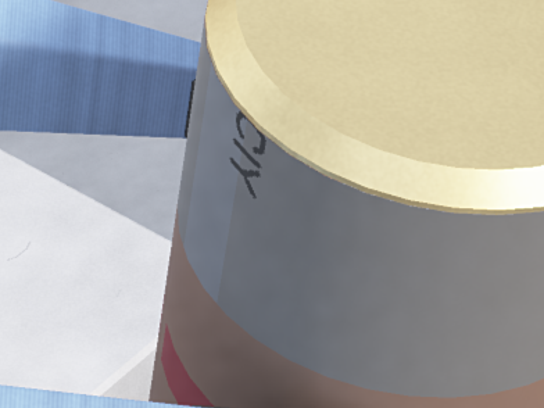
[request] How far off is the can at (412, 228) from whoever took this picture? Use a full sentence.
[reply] The distance from the camera to the can at (412, 228) is 16.3 inches.
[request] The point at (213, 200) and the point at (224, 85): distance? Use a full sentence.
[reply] A straight line from the point at (213, 200) to the point at (224, 85) would be 0.8 inches long.
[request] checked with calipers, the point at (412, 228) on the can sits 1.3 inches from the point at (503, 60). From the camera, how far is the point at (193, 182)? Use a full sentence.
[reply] Relative to the camera, the point at (193, 182) sits at a depth of 17.6 inches.
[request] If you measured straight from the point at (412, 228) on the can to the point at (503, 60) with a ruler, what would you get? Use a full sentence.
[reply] A straight line from the point at (412, 228) on the can to the point at (503, 60) would be 1.3 inches long.
